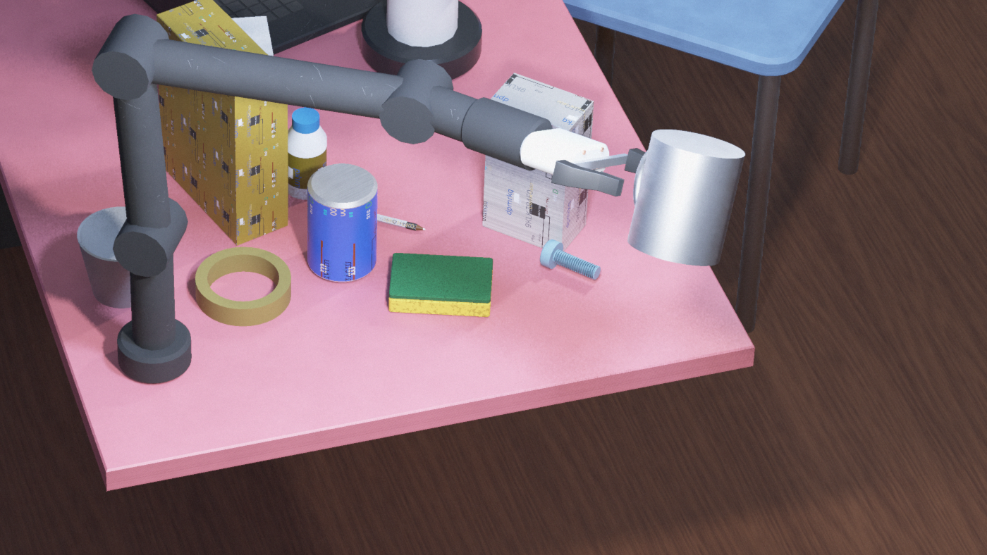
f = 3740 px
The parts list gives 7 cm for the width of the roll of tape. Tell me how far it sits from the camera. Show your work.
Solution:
True span ≈ 7.0 cm (given)
Endpoints: (195, 286), (290, 286)
Apparent span = 290 - 195 = 95 px
Distance = focal length × true span / apparent span = 3740 × 7.0 / 95 = 275.6 cm
